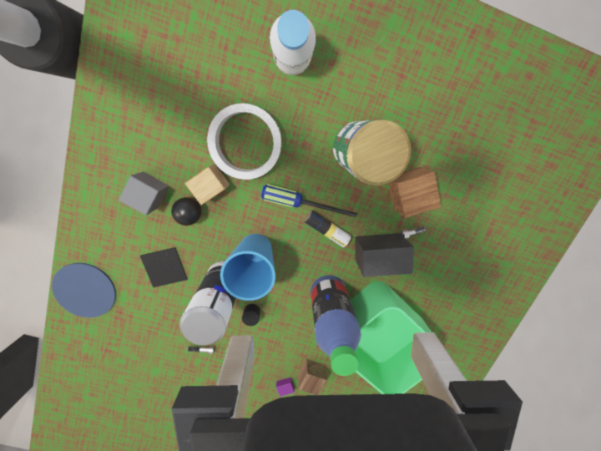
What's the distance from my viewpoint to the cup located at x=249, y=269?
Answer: 457 mm
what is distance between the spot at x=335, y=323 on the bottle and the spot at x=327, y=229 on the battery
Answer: 133 mm
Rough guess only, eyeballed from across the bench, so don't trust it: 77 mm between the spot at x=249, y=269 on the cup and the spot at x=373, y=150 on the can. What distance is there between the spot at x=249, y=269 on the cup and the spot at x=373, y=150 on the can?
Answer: 247 mm
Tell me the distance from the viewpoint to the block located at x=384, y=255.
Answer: 423 mm
